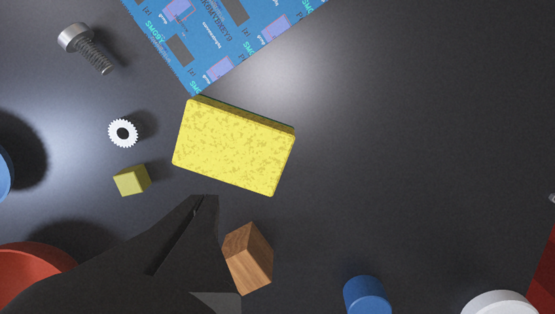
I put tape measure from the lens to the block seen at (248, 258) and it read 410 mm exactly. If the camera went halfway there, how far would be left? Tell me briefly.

Going by the figure you gave, it's 205 mm.

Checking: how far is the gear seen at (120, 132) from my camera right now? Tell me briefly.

Depth: 419 mm.

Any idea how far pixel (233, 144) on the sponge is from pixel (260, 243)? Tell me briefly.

Straight line: 166 mm.

